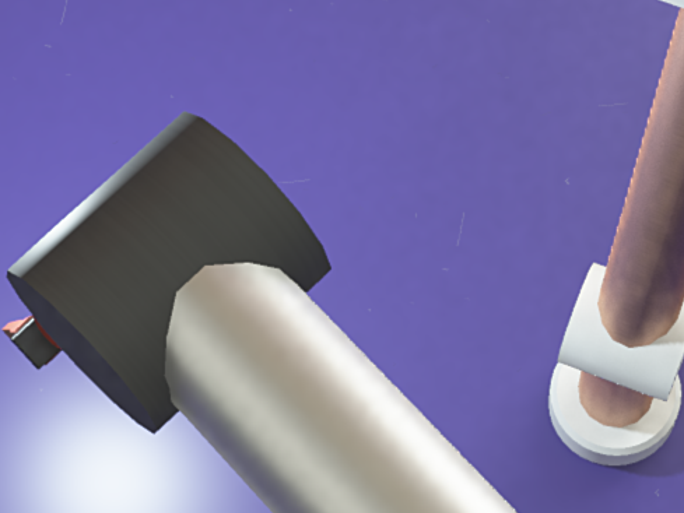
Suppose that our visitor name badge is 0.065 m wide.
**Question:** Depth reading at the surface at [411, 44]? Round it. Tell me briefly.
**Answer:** Looks like 2 m.

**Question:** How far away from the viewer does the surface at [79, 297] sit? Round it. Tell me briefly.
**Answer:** Depth: 1.4 m.

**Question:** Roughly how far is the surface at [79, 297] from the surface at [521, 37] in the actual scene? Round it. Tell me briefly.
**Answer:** About 0.7 m apart.

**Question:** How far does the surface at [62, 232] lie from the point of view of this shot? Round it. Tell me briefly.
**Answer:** That's 1.4 m.

